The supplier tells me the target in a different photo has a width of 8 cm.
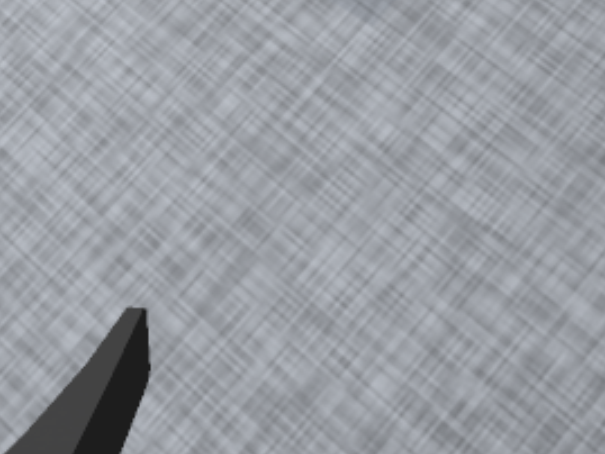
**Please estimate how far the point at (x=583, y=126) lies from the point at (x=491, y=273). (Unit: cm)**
roughly 4 cm

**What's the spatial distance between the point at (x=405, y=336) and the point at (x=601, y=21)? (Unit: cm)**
roughly 8 cm

